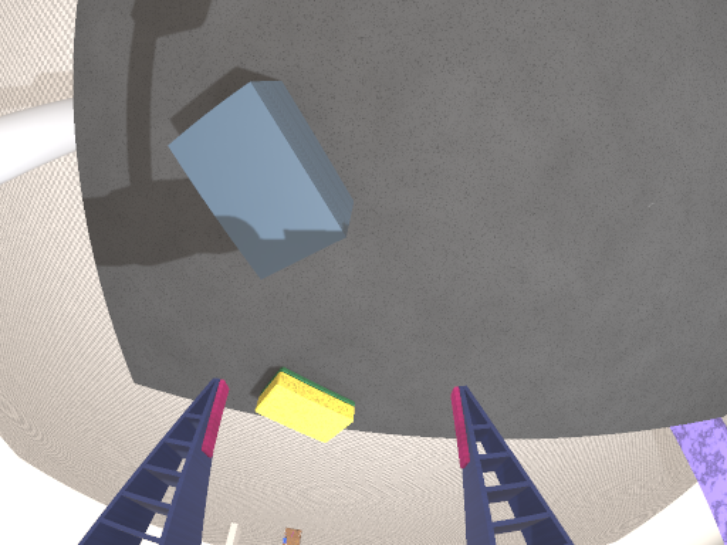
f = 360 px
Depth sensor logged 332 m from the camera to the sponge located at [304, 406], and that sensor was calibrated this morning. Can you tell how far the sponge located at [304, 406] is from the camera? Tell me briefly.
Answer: 332 m can't be right. It looks like about 332 mm.
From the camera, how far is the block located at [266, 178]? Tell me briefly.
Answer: Roughly 184 mm.
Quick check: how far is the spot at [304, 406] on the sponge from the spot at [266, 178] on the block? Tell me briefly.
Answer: Looks like 236 mm.
